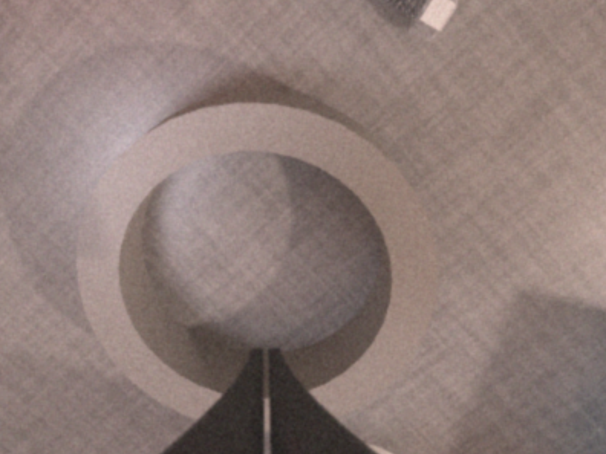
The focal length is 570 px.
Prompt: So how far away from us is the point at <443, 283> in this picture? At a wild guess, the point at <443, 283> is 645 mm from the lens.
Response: Close to 184 mm.

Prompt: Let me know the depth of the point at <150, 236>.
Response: 178 mm from the camera.

